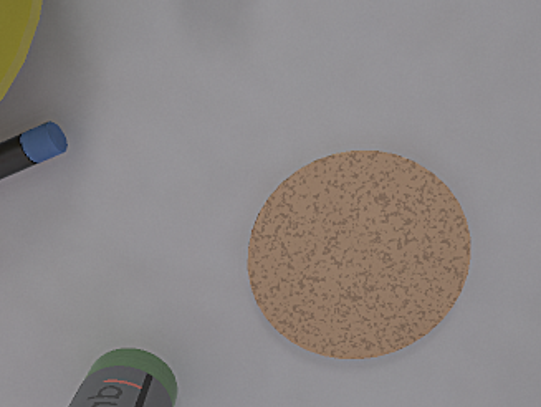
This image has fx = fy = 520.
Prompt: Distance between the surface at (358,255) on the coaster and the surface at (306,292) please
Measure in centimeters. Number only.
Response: 2.6

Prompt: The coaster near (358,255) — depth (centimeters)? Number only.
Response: 21.2

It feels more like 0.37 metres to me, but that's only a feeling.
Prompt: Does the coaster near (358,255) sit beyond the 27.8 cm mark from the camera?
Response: no

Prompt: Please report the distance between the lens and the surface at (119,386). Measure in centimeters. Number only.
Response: 19.7

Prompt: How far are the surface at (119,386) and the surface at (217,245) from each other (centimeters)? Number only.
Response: 6.9

